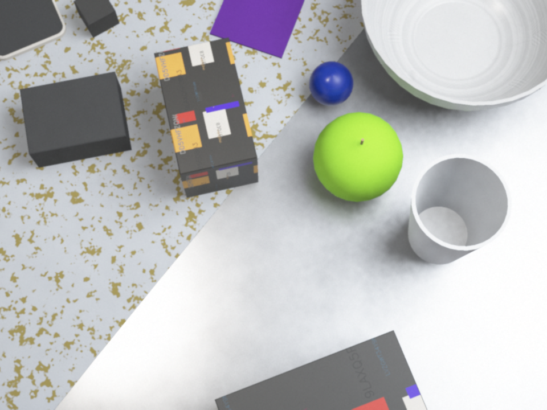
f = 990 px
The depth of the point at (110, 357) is 85.7 centimetres.
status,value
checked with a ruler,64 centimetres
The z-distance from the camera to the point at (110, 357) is 64 centimetres.
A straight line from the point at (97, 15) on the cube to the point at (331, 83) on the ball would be 16.9 centimetres long.
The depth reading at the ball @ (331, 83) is 65.8 centimetres.
